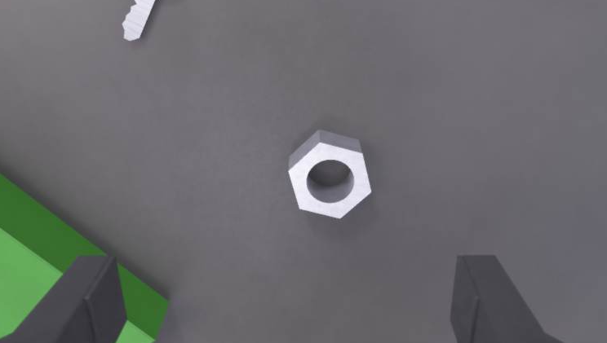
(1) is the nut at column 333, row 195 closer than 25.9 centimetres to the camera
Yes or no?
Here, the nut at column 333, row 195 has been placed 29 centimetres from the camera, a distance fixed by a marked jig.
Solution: no
